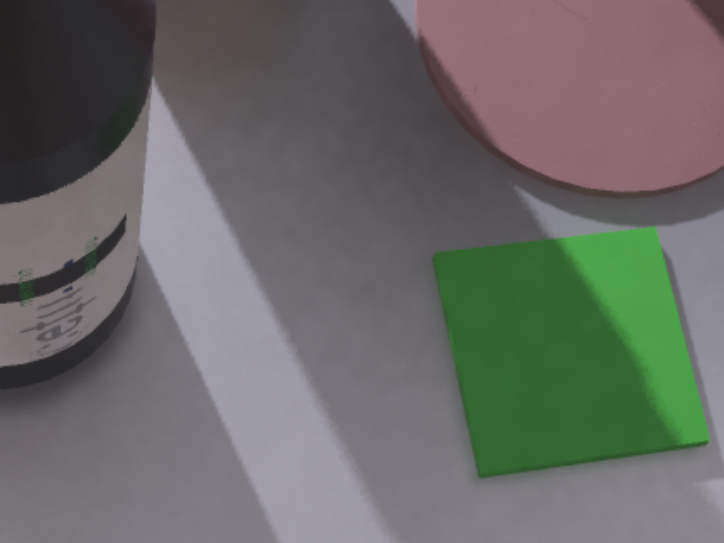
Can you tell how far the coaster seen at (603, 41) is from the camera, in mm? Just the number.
547
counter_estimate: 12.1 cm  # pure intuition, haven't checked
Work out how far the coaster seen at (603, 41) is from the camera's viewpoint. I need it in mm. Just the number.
547
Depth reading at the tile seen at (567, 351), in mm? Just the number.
511
